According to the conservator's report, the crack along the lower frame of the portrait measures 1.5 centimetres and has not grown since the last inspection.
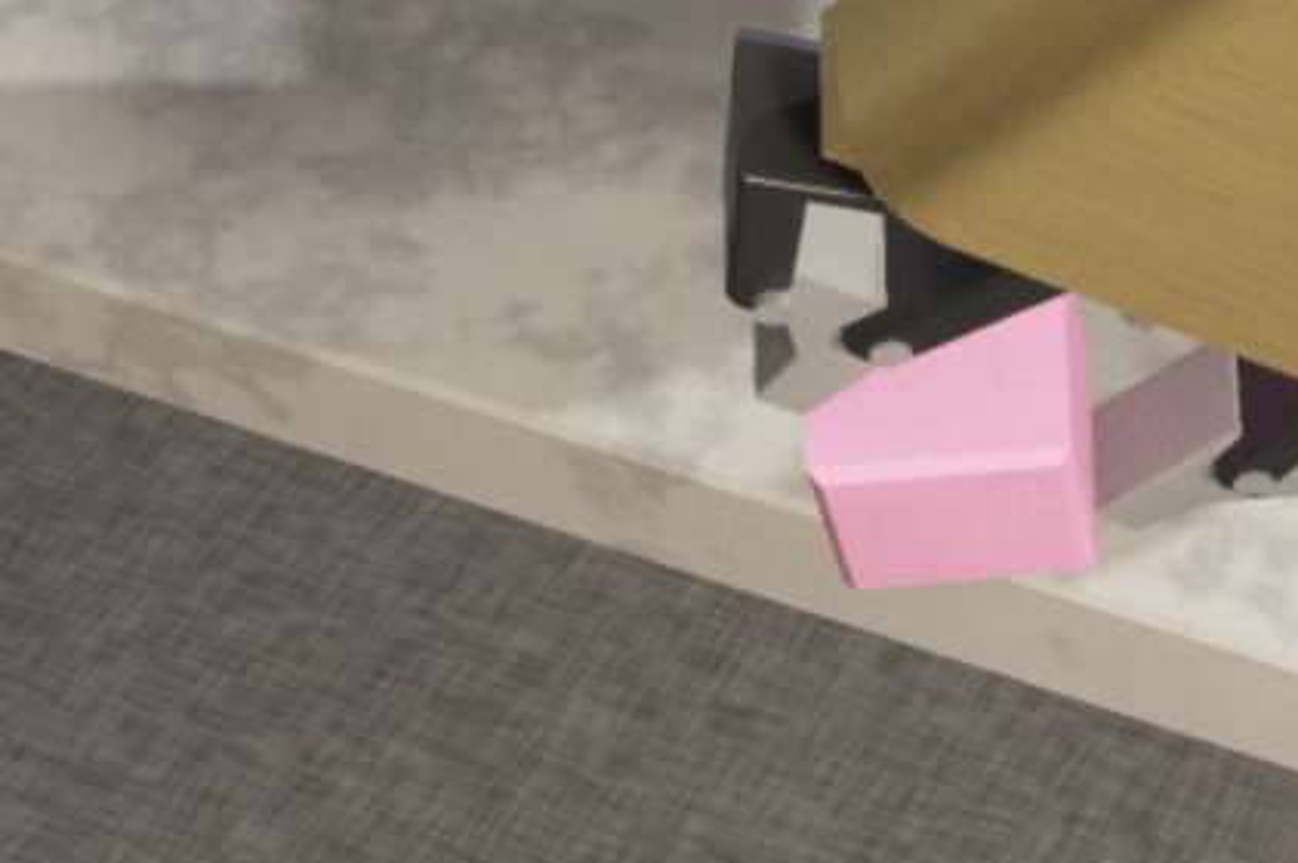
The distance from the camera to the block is 50 centimetres.
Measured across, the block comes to 3 centimetres.
